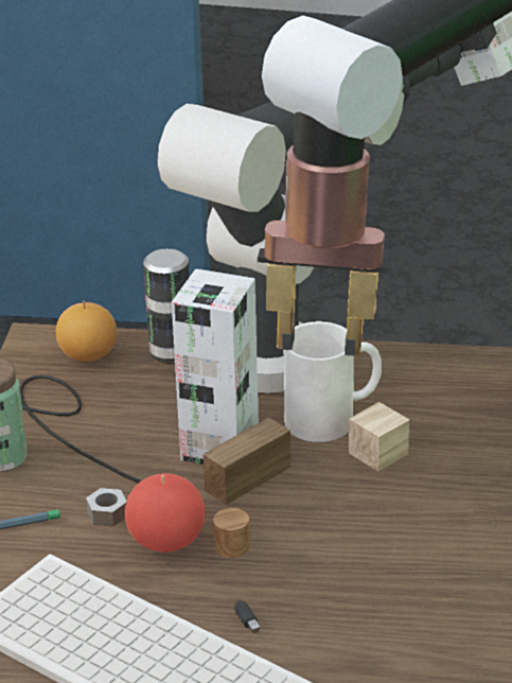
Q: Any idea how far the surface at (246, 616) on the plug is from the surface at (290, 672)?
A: My estimate is 9 cm.
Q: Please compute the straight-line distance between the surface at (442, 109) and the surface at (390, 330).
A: Somewhere around 113 cm.
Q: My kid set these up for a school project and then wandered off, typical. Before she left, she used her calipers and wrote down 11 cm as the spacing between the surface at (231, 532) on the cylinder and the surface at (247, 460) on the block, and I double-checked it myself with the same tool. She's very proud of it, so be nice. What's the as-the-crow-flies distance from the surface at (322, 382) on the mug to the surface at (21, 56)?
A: 183 cm
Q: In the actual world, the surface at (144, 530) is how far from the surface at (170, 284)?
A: I get 37 cm.
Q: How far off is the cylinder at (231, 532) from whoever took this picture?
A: It's 179 cm away.
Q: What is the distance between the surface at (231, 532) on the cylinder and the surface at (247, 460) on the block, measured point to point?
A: I'll go with the given 11 cm.
